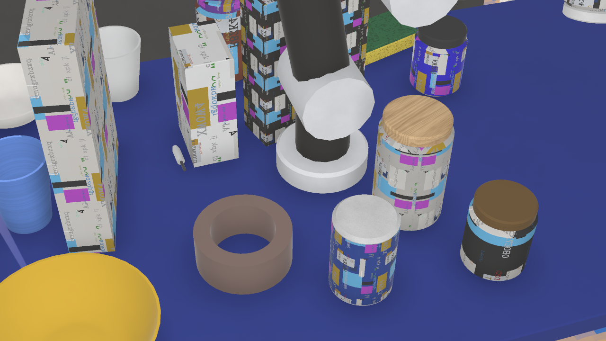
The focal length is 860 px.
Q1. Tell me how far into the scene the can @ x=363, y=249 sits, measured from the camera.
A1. 35.4 inches

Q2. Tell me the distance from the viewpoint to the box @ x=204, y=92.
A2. 41.6 inches

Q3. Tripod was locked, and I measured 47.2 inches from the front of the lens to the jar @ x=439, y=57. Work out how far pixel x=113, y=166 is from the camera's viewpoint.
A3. 42.4 inches

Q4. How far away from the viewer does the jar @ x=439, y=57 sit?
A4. 47.2 inches

